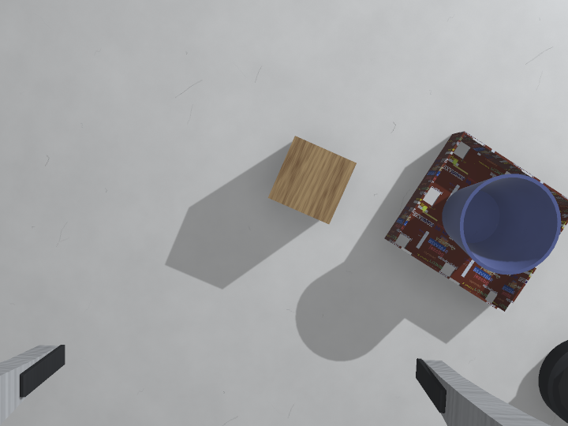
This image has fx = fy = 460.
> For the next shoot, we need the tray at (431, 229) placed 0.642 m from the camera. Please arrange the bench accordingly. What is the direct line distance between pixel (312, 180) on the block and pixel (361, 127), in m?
0.095 m
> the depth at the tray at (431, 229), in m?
0.46 m
